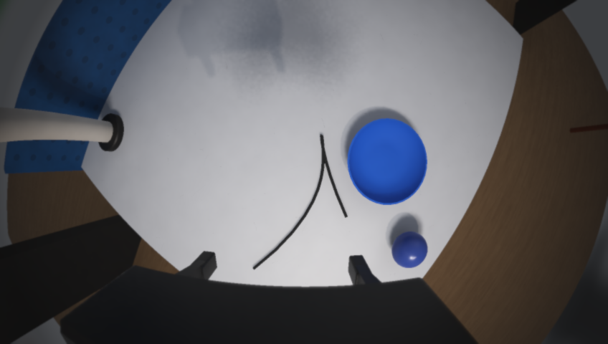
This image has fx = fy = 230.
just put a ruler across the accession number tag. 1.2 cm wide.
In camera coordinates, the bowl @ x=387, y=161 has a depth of 38.2 cm.
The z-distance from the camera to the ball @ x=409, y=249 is 32.8 cm.
